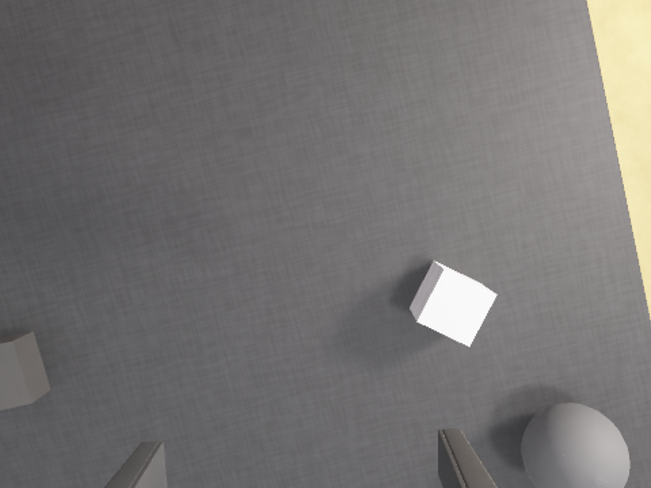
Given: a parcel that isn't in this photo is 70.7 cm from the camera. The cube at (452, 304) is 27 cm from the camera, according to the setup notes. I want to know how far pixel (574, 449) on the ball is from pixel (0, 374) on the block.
Approx. 29.8 cm.
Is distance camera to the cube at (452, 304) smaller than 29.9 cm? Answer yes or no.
Yes.
